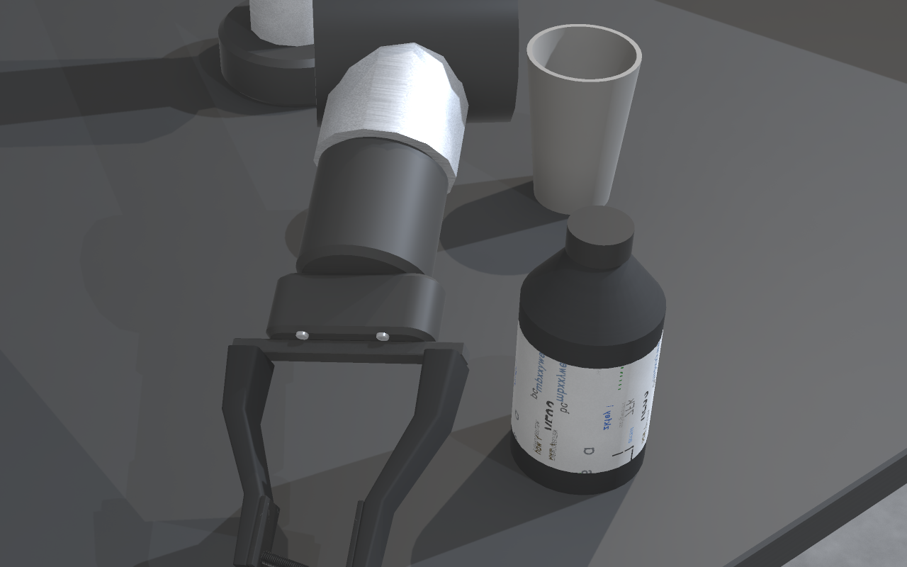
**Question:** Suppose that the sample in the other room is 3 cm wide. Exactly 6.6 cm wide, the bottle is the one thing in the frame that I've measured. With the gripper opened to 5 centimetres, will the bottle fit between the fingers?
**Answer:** nope

